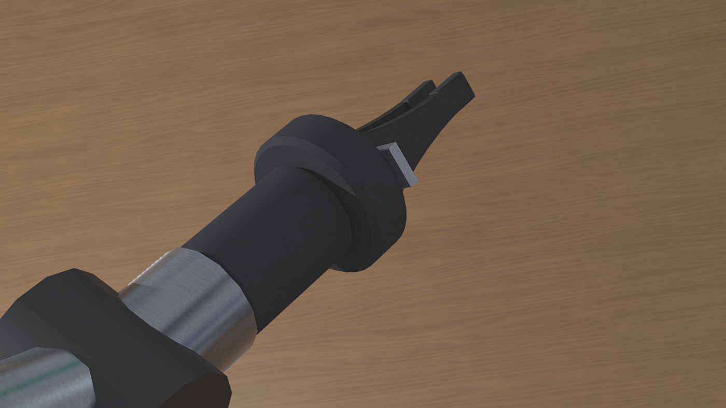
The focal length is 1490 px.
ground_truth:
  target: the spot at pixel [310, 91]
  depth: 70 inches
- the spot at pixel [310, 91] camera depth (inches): 70
